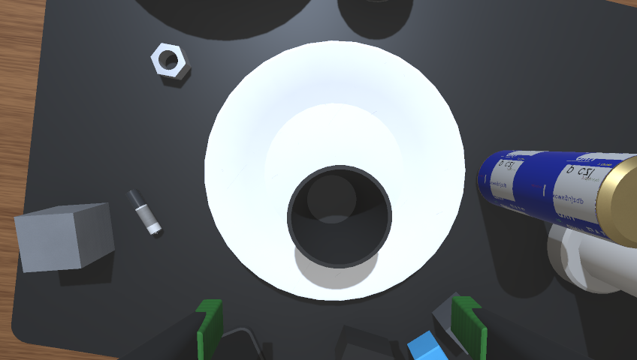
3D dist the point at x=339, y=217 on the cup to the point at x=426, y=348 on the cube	148 mm.
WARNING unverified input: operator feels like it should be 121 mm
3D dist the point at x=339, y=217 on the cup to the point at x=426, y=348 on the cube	148 mm.
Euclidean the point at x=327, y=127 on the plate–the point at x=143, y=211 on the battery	183 mm.
